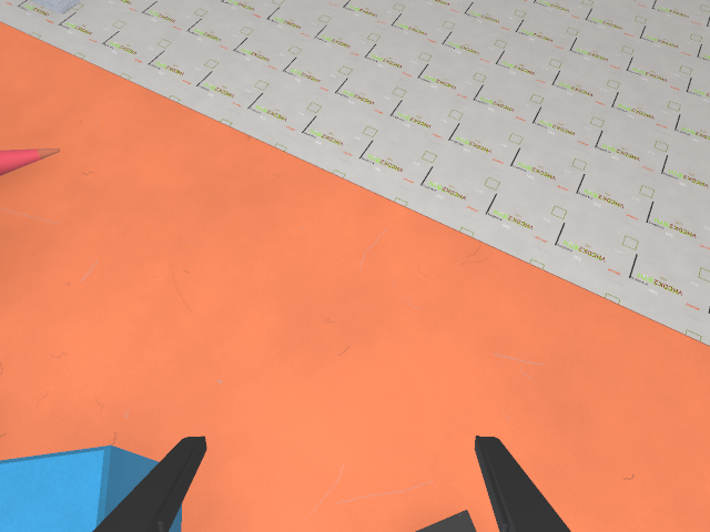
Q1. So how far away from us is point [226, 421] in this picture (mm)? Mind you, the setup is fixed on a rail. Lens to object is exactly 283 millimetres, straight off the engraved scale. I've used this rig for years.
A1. 283

